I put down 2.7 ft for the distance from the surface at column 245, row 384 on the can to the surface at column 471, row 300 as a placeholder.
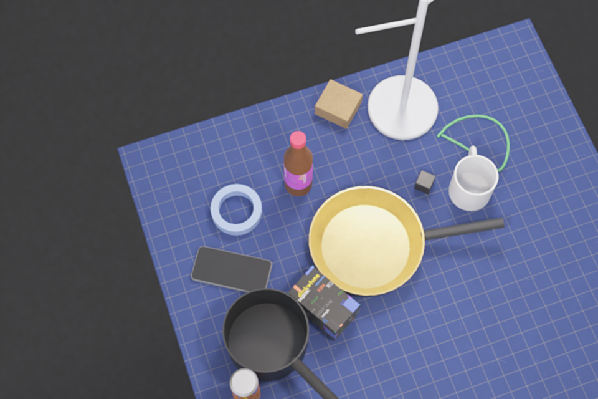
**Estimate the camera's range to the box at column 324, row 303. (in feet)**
Approx. 6.8 ft.

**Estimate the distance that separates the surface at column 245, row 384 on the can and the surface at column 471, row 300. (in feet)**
Approx. 1.7 ft.

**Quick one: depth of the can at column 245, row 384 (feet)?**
Approx. 6.4 ft.

